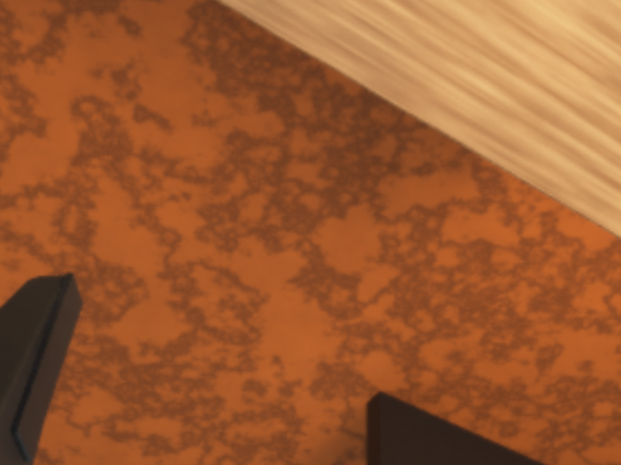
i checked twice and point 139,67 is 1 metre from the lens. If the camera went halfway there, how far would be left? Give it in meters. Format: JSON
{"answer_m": 0.5}

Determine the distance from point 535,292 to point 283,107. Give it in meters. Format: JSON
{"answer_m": 0.4}

